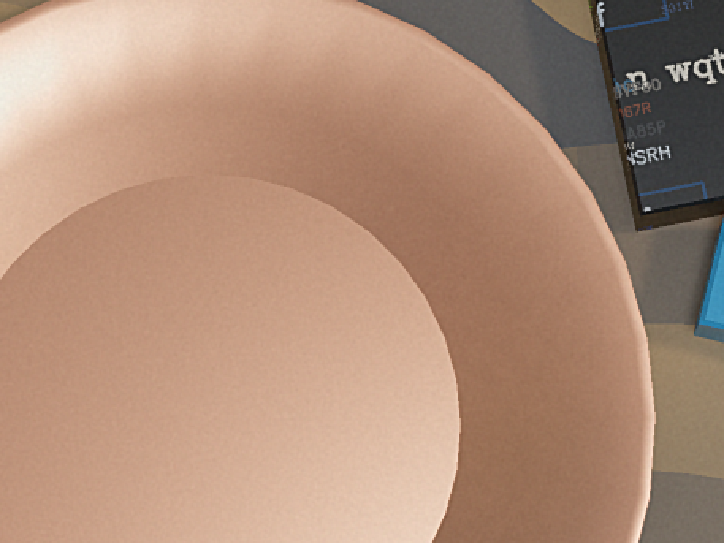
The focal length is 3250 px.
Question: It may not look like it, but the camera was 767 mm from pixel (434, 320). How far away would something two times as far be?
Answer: 1534 mm.

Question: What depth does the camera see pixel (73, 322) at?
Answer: 771 mm.

